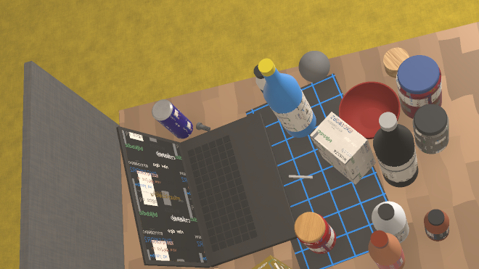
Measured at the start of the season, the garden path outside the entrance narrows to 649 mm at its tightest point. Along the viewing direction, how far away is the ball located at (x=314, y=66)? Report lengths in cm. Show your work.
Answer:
Real size ≈ 7.0 cm
Edges: (299, 66), (329, 66)
Size in the image = 329 − 299 = 30 px
Focal length ≈ 610 px
Depth = focal length × real size ÷ size in the image = 610 × 7.0 ÷ 30 = 142.3 cm
